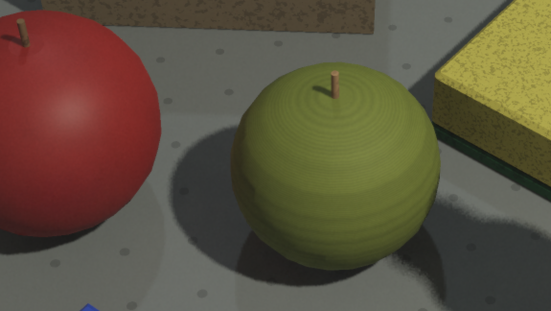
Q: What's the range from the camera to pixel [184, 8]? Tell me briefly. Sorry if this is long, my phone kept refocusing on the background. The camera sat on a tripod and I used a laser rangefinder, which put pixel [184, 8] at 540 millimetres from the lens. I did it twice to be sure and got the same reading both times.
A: 540 millimetres.
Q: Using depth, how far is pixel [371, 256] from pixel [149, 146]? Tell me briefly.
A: It comes to 85 millimetres.
